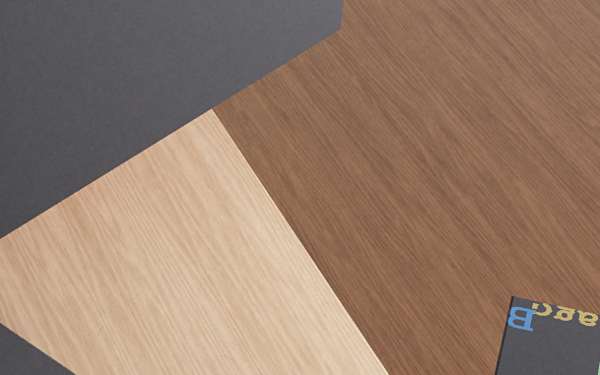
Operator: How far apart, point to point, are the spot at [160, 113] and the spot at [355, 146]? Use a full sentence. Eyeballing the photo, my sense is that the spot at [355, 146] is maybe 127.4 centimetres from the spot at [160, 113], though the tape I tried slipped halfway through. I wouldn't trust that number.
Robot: Between the spot at [160, 113] and the spot at [355, 146], the distance is 170.6 centimetres.
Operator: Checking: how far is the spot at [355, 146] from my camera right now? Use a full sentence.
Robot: In camera coordinates, the spot at [355, 146] has a depth of 247.8 centimetres.
